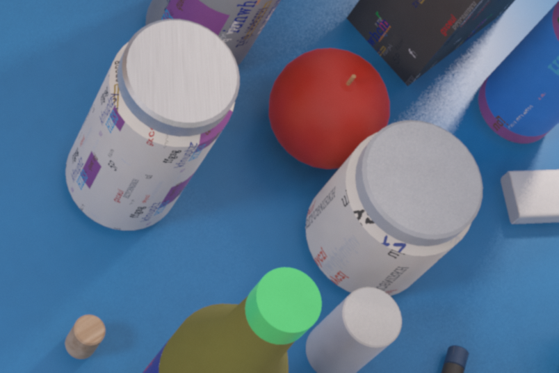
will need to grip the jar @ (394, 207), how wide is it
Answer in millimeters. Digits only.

76

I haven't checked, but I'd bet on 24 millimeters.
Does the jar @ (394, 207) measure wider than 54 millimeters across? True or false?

true

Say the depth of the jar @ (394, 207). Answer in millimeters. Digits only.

904

